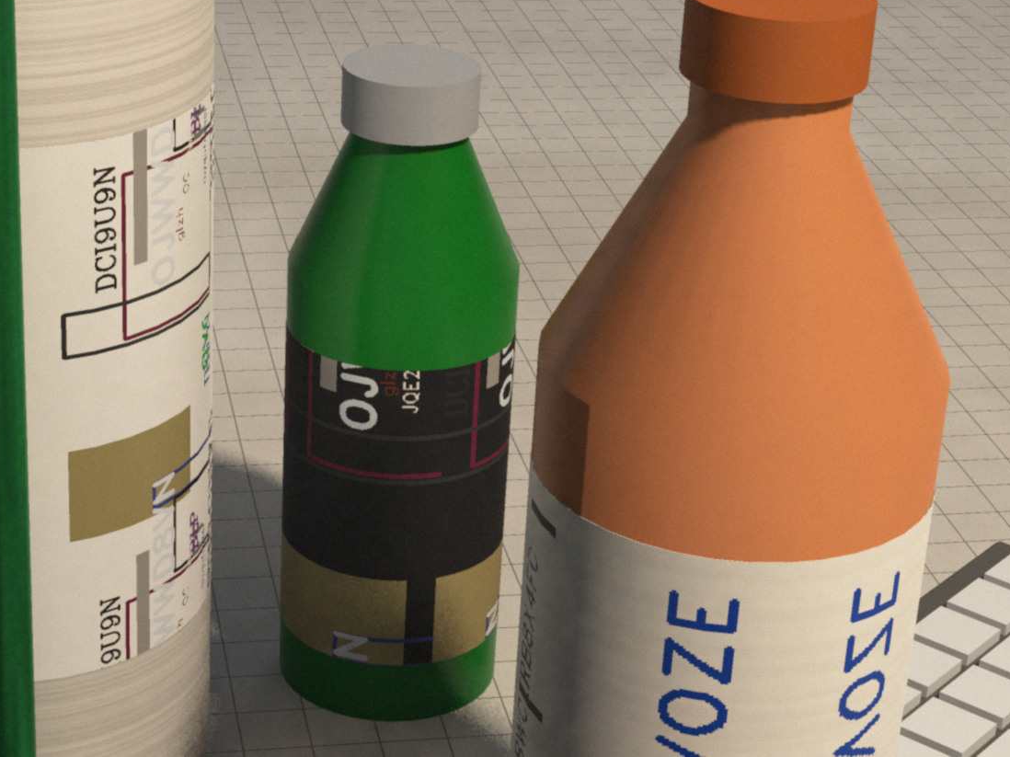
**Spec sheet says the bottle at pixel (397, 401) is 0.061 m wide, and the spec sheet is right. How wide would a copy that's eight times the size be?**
0.488 m.

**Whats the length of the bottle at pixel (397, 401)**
0.186 m.

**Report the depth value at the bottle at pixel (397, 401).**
0.63 m.

